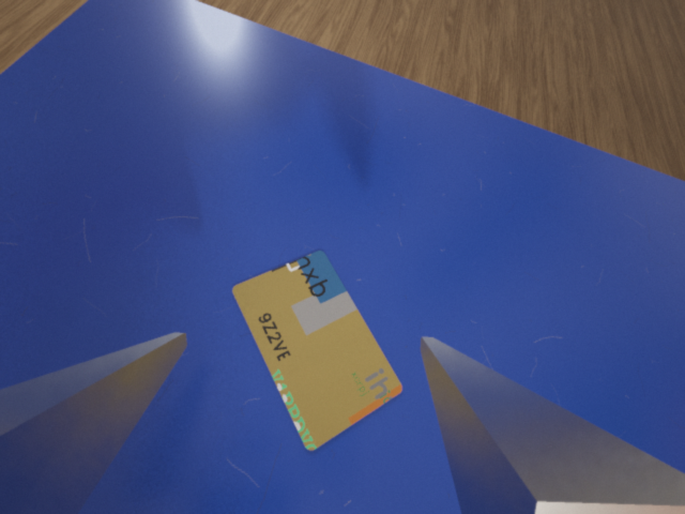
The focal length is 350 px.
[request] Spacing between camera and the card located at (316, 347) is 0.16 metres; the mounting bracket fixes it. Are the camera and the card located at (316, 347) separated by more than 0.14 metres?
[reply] yep
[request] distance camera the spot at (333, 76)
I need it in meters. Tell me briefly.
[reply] 0.25 metres.
